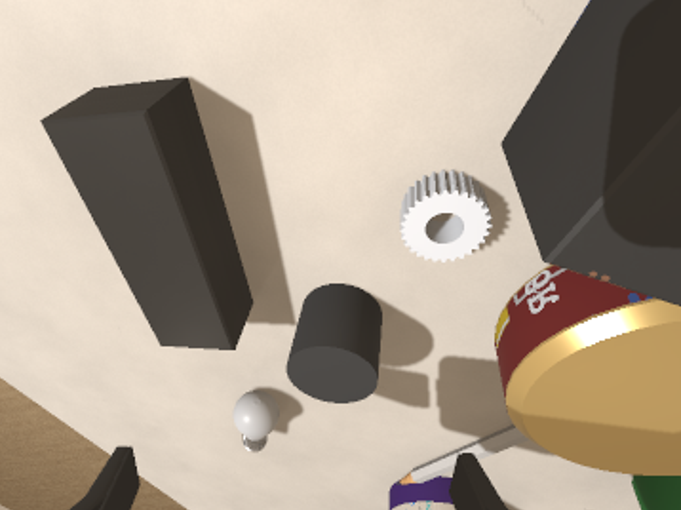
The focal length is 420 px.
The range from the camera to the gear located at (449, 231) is 0.14m.
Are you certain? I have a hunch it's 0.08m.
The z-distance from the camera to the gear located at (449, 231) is 0.14m.
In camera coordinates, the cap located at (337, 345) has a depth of 0.14m.
